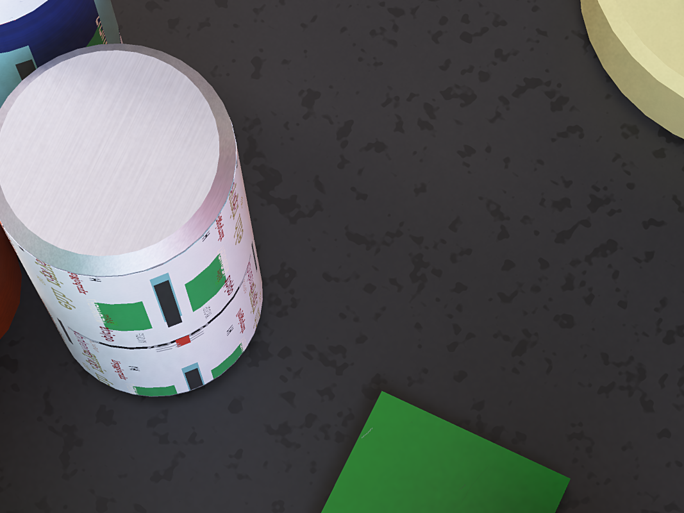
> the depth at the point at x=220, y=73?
624 millimetres
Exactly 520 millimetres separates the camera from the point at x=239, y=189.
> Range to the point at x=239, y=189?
520 millimetres
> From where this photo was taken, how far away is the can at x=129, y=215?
497 millimetres
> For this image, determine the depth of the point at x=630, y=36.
614 millimetres
